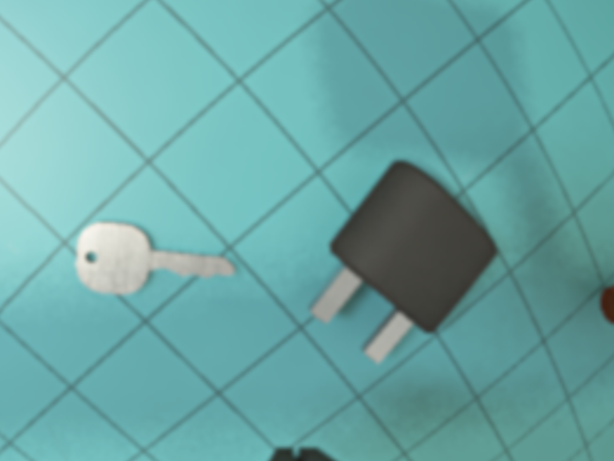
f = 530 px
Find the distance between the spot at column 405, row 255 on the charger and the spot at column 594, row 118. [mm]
98 mm
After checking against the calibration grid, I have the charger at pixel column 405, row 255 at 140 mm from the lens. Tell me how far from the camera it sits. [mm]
140 mm
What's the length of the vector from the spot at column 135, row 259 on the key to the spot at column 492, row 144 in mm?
117 mm
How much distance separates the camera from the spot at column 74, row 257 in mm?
144 mm
